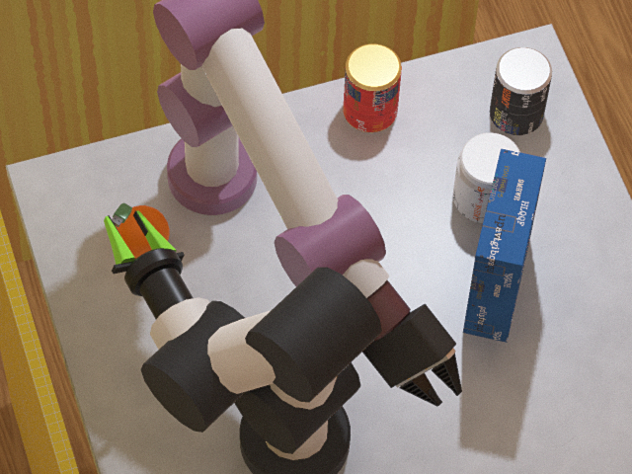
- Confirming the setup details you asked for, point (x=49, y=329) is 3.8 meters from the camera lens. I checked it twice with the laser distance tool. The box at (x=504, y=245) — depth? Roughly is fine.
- About 2.8 meters.
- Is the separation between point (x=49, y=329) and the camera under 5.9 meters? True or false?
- True.
